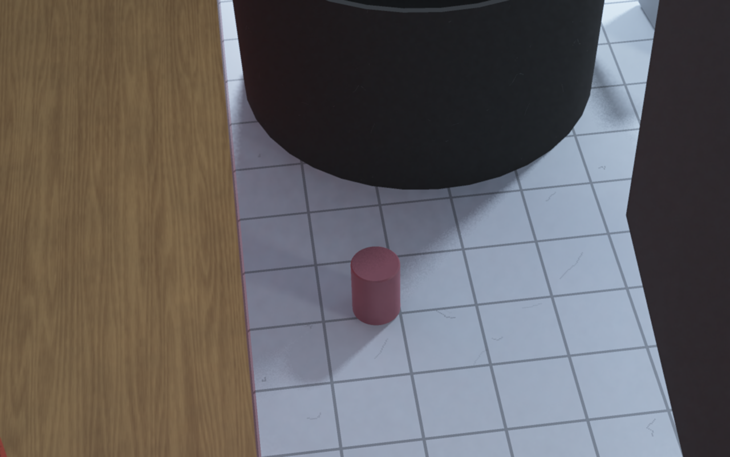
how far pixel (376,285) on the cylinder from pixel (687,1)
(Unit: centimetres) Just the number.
21.9
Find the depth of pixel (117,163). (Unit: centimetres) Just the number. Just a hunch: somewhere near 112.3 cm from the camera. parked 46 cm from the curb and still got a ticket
179.4
